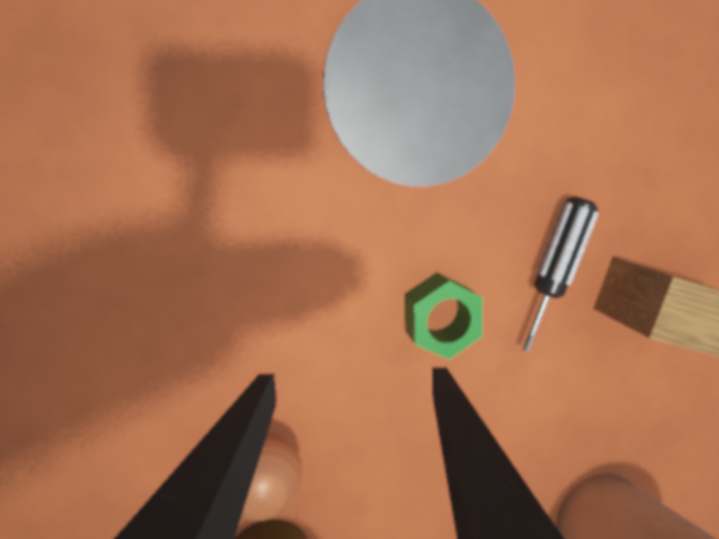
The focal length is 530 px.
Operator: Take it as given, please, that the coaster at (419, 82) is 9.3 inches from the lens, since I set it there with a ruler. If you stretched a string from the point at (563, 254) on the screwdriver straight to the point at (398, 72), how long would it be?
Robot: 4.7 inches
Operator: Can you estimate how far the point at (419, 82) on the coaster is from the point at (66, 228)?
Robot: 6.6 inches
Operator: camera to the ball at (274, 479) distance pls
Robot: 9.3 inches
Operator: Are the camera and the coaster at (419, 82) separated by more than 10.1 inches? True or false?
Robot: False
